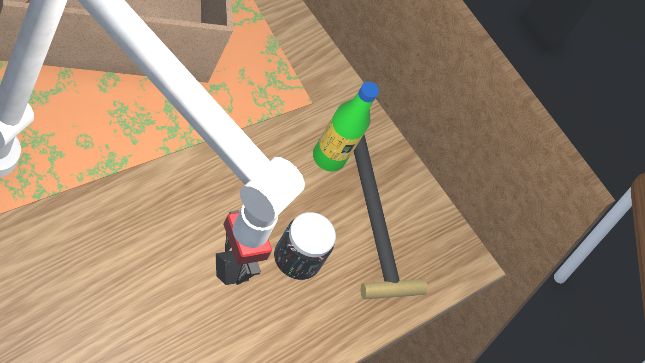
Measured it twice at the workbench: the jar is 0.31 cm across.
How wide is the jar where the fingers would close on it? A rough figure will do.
0.31 cm can't be right. It looks like about 8 cm.
